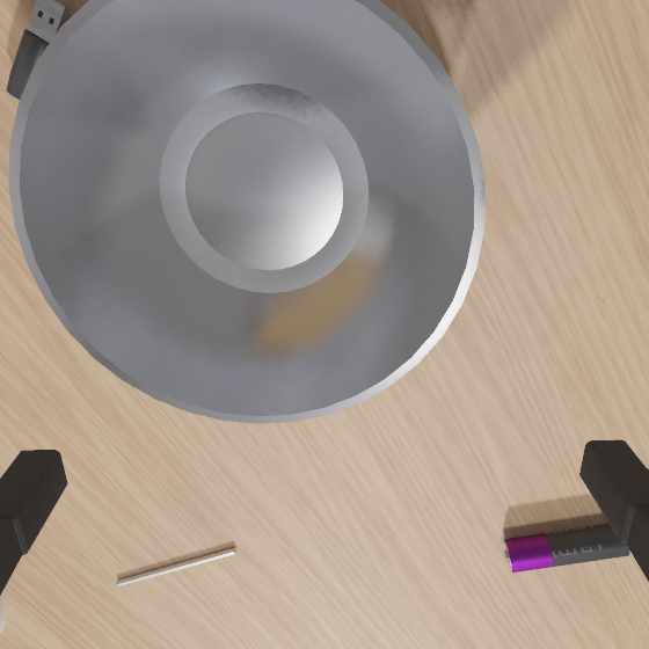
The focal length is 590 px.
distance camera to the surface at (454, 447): 251 millimeters
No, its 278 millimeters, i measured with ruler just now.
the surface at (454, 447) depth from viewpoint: 278 millimeters
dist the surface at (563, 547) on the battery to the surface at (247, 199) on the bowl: 219 millimeters
